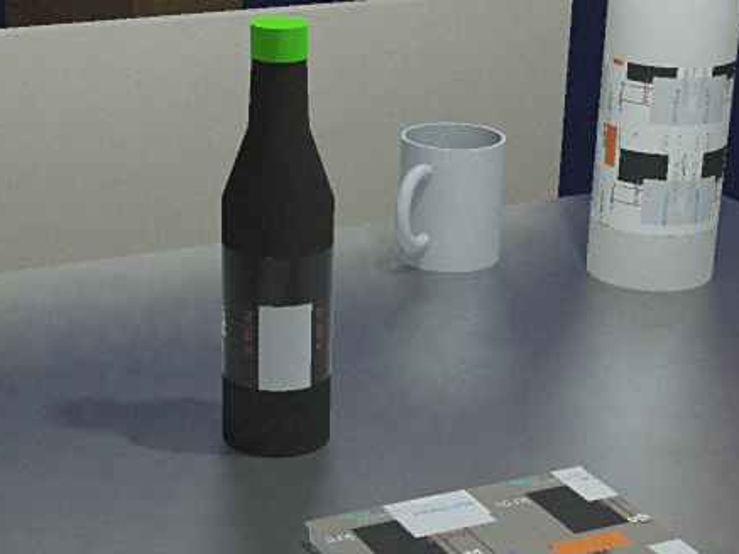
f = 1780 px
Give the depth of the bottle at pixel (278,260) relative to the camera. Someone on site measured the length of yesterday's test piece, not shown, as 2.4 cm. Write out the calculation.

Real span ≈ 23.4 cm
Endpoints: (278, 17), (278, 456)
Apparent span = 456 − 17 = 439 px
Distance = focal length × real span / apparent span = 1780 × 23.4 / 439 = 94.9 cm
